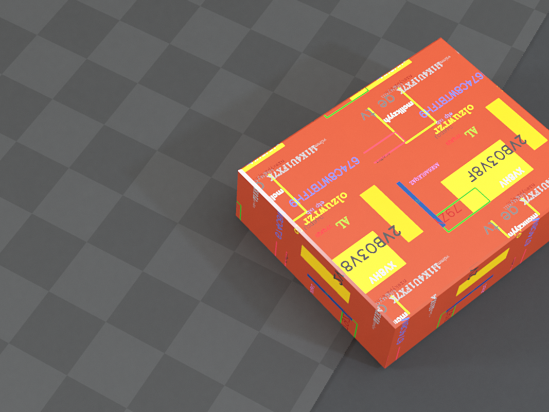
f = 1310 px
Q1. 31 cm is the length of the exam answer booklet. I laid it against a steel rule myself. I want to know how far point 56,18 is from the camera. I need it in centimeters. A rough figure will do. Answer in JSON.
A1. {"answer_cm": 47}

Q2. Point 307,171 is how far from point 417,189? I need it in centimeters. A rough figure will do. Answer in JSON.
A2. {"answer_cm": 3}

